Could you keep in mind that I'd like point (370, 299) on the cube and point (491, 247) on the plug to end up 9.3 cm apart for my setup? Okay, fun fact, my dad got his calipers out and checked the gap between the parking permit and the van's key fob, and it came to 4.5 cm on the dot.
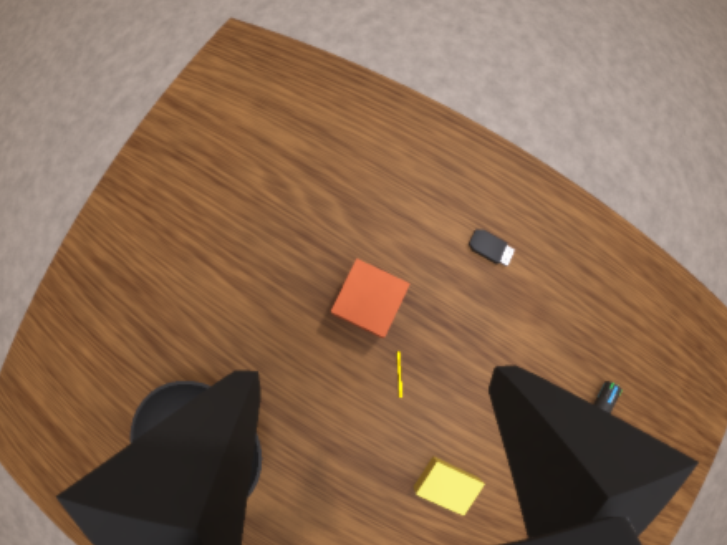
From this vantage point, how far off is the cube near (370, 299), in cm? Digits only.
30.5
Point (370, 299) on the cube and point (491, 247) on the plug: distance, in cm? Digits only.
13
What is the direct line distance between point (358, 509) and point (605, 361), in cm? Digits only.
27.7
